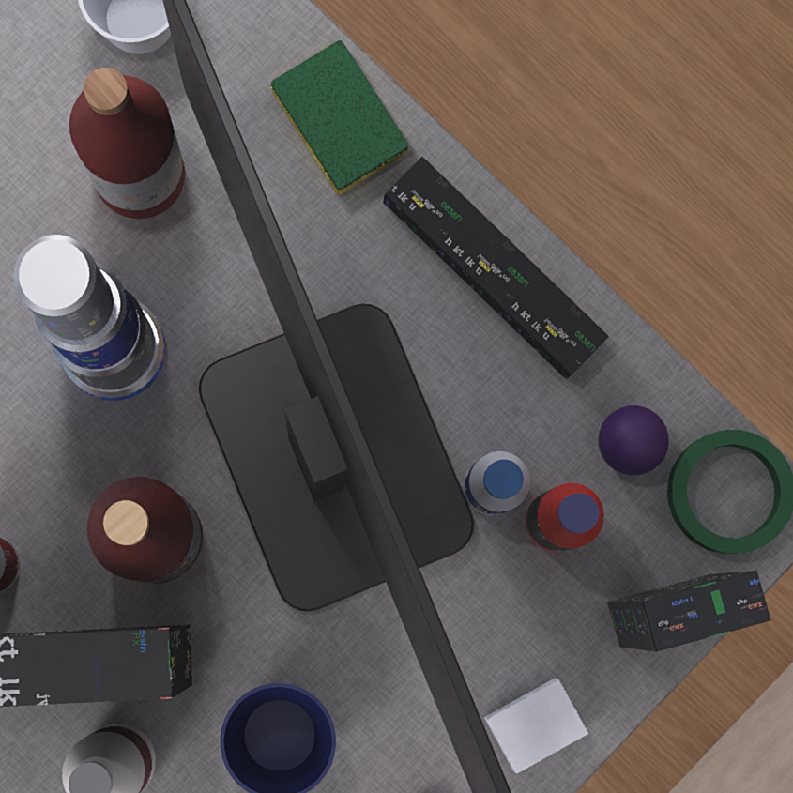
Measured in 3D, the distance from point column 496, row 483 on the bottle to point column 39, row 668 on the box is 0.4 m.
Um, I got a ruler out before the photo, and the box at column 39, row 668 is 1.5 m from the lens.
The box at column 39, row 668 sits 1.5 m from the camera.
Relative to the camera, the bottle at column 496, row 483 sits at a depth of 1.7 m.
